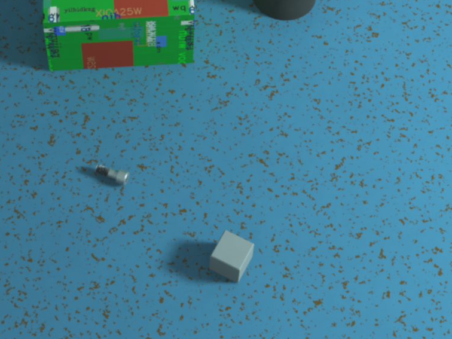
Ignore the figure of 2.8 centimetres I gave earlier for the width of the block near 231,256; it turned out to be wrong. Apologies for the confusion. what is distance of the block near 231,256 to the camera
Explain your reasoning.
Physical size ≈ 2.9 cm
Endpoints: (214, 247), (248, 264)
Size in the image = √((248 - 214)² + (264 - 247)²) = 38 px
Focal length ≈ 1200 px
Distance = focal length × physical size / size in the image = 1200 × 2.9 / 38 = 91.6 cm
